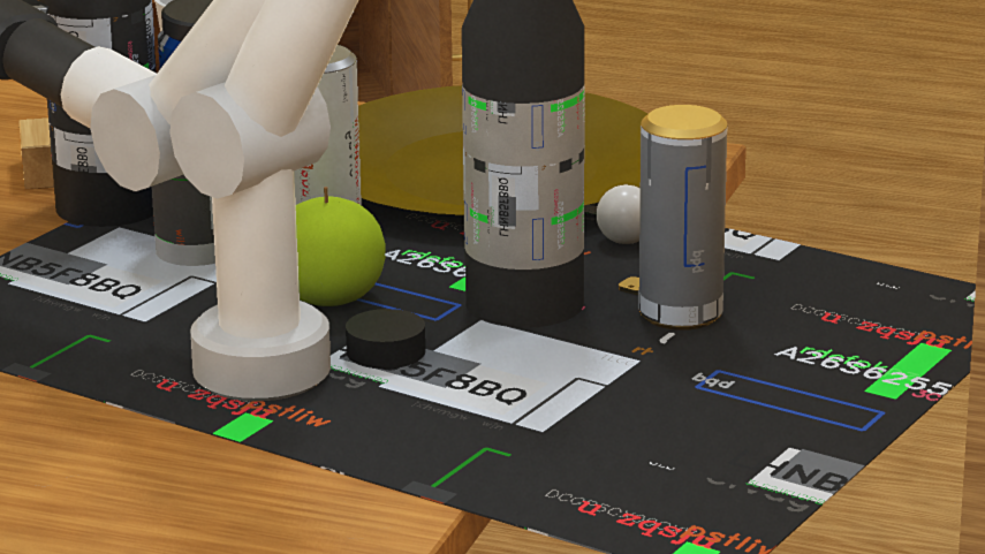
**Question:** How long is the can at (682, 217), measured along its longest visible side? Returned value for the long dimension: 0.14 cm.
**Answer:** About 0.14m, going by the photo. Is 0.14 cm a typo?

